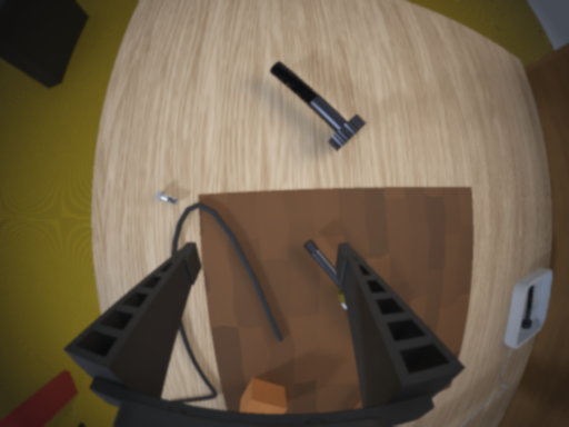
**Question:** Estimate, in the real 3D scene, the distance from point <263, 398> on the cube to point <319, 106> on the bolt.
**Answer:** Approximately 277 mm.

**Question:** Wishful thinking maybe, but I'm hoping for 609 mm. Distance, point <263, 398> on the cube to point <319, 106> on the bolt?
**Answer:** Somewhere around 277 mm.

